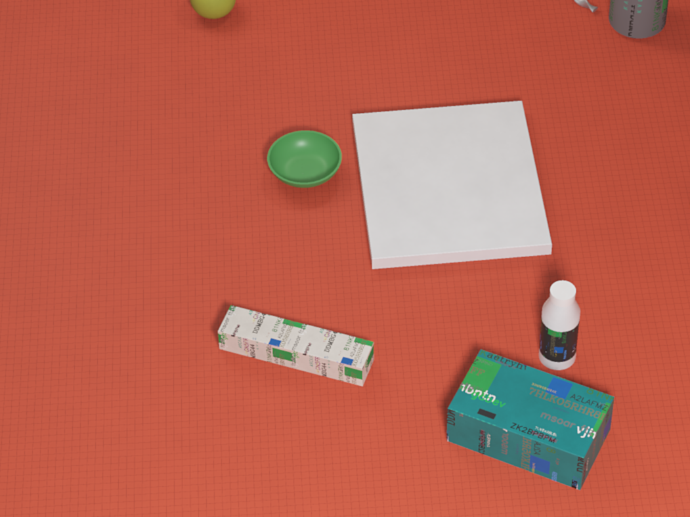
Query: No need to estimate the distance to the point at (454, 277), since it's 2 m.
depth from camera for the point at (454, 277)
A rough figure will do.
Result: 2 m
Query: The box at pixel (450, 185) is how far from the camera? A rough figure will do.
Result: 2.1 m
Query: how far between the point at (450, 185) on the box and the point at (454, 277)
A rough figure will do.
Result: 0.1 m
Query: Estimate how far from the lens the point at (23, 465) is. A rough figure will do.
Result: 1.9 m
